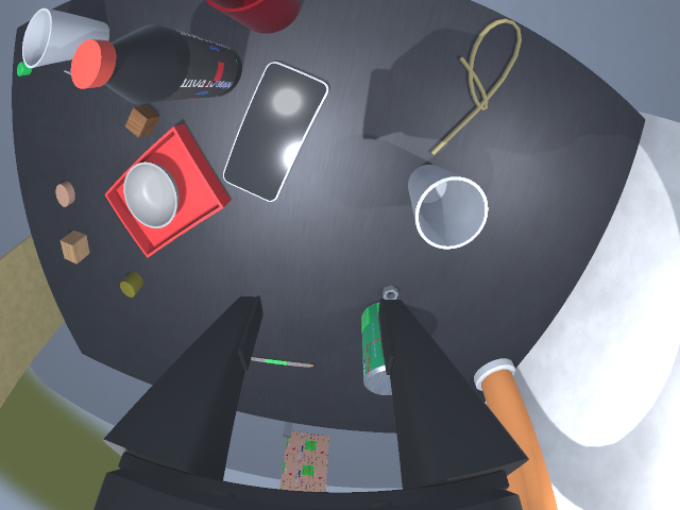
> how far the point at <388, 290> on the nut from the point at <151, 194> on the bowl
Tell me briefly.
About 35.2 centimeters.
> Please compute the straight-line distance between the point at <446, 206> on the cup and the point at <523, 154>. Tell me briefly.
roughly 12.8 centimeters
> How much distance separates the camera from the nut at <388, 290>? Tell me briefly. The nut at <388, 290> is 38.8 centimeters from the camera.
The depth is 38.8 centimeters.
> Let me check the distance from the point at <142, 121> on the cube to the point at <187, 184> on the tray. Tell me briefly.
Straight line: 10.1 centimeters.
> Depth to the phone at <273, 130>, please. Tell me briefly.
28.7 centimeters from the camera.
